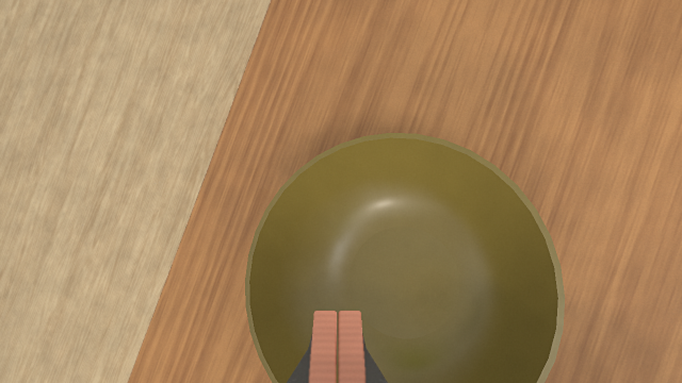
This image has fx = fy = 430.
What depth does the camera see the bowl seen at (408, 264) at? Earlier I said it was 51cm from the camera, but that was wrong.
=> About 28.2cm.
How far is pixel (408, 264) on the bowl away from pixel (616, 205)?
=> About 12.7cm.
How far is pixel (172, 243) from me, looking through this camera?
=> About 111.5cm.
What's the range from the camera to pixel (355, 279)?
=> About 29.1cm.
